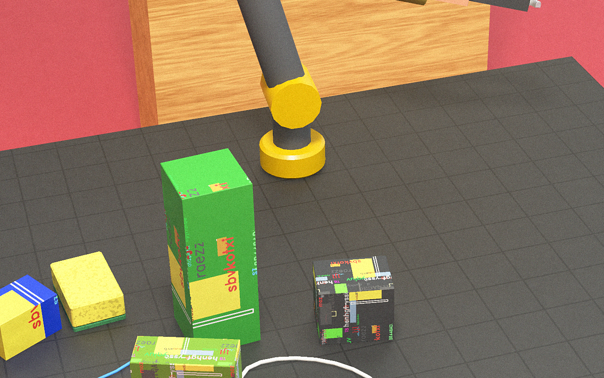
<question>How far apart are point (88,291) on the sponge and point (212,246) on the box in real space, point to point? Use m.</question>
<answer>Looks like 0.19m.</answer>
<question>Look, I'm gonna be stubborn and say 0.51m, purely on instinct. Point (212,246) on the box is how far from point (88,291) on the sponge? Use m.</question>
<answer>0.19m</answer>
